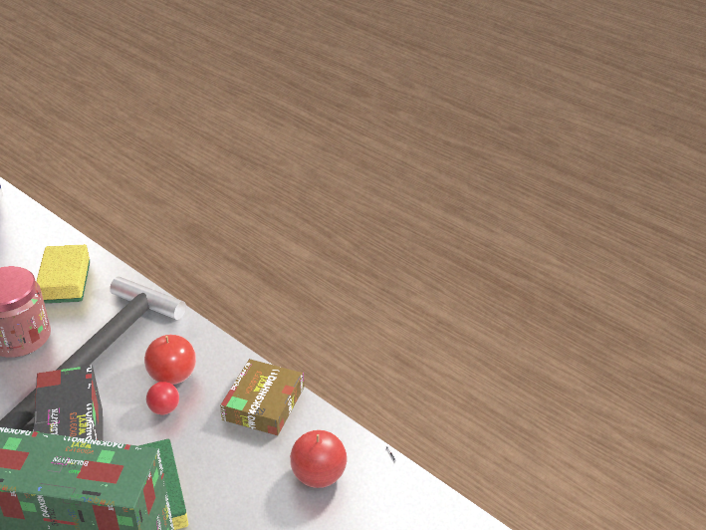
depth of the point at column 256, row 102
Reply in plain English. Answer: About 3197 mm.
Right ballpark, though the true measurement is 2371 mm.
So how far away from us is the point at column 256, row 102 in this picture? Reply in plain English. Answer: 2371 mm.
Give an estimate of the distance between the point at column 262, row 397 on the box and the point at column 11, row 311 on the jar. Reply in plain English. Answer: It comes to 250 mm.
